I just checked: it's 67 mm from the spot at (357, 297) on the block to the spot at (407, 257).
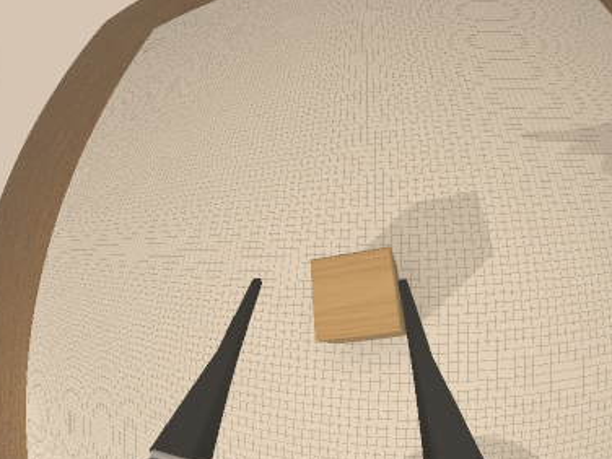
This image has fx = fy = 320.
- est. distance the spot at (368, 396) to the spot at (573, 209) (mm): 209
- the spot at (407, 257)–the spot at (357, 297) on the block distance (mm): 67
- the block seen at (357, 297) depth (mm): 176
